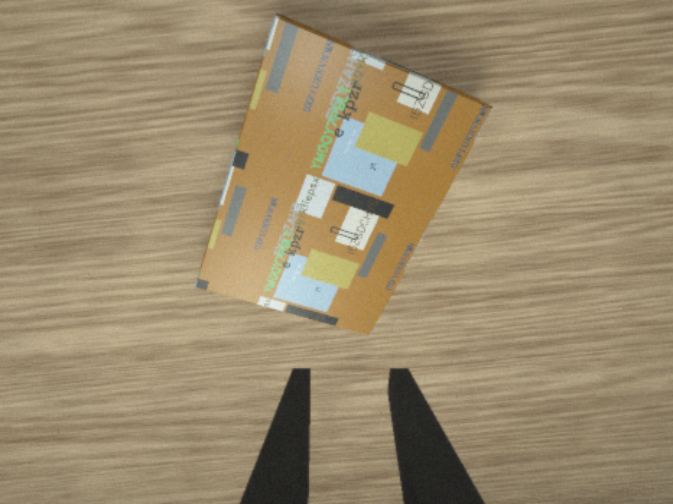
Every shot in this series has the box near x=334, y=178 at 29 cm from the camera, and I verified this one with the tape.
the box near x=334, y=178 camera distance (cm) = 29
